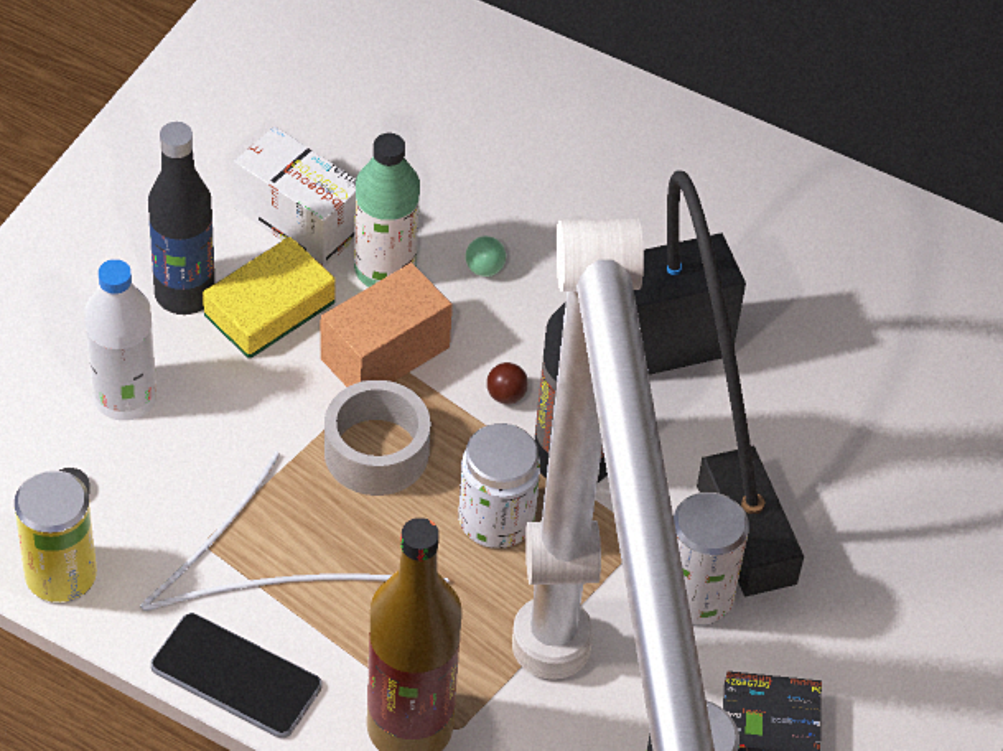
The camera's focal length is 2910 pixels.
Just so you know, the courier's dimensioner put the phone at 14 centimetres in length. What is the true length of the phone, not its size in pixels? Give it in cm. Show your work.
Real size = 14.0 cm (given)
So the length is 14.0 cm.
